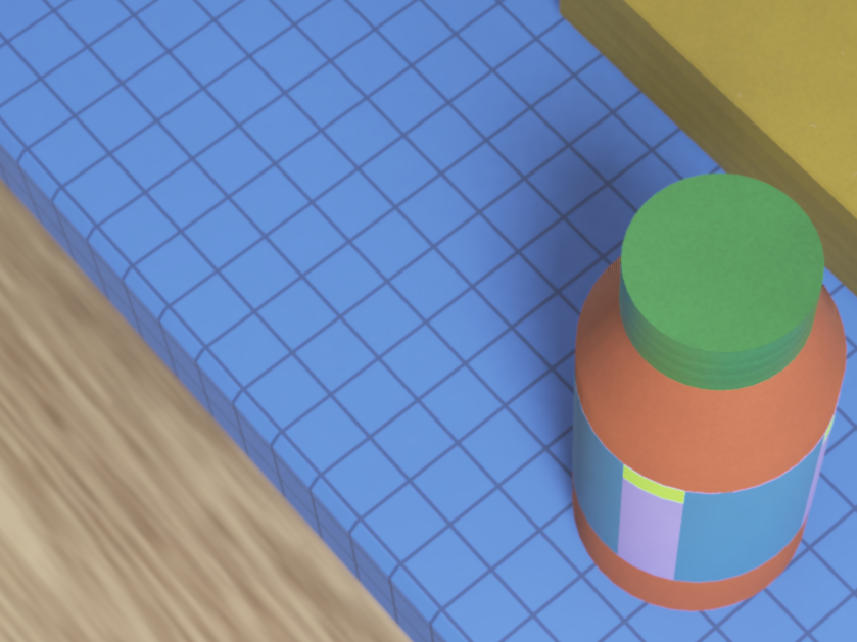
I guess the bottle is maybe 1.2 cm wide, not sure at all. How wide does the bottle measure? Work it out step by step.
Distance ≈ 37.1 cm
Endpoints: (574, 386), (838, 398)
Apparent span = √((838 - 574)² + (398 - 386)²) = 264 px
Focal length ≈ 2370 px
True span = distance × apparent span / focal length = 37.1 × 264 / 2370 = 4.1 cm
